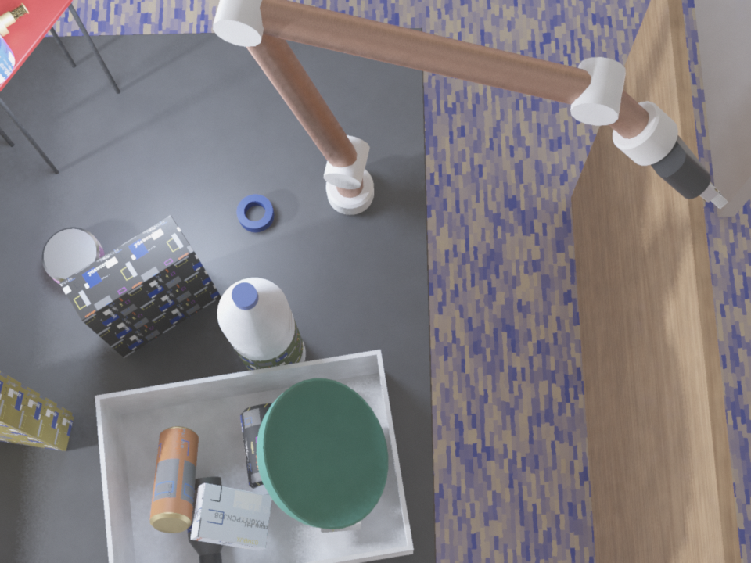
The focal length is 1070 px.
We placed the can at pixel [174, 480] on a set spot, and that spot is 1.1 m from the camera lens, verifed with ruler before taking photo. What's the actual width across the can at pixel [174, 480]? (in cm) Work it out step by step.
Distance ≈ 110.0 cm (from the question)
Endpoints: (155, 477), (194, 481)
Size in the image = √((194 − 155)² + (481 − 477)²) = 39 px
Actual size = distance × size in the image ÷ focal length = 110.0 × 39 ÷ 1070 = 4.0 cm
